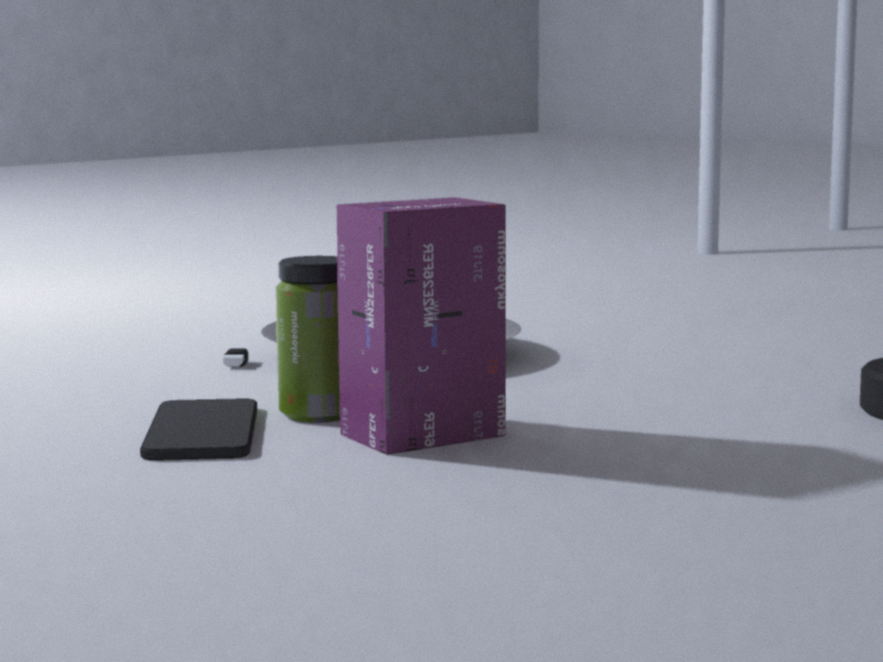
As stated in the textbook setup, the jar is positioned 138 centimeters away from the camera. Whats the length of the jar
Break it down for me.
Depth ≈ 138.0 cm (from the question)
Edges: (305, 255), (309, 422)
Size in pixels = √((309 − 305)² + (422 − 255)²) = 167 px
Focal length ≈ 1520 px
Real size = depth × size in pixels / focal length = 138.0 × 167 / 1520 = 15.2 cm
